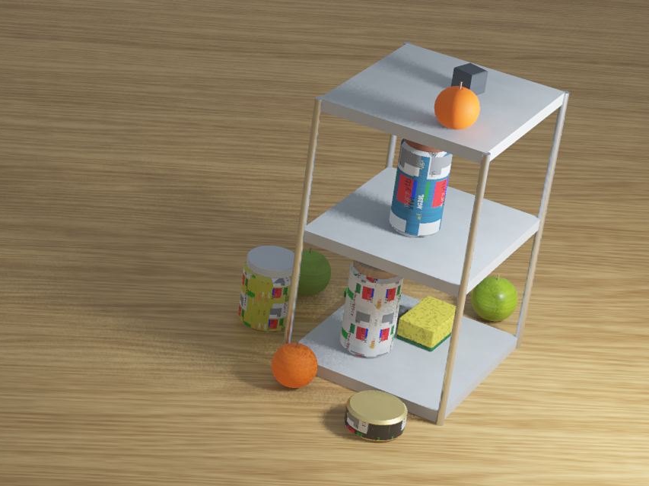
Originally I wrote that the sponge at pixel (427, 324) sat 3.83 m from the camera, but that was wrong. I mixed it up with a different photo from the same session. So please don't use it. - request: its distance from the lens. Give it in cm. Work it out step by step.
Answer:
True span ≈ 7.4 cm
Edges: (404, 314), (450, 332)
Span in the image = √((450 - 404)² + (332 - 314)²) = 49 px
Focal length ≈ 1990 px
Distance from the camera = focal length × true span / span in the image = 1990 × 7.4 / 49 = 300.5 cm
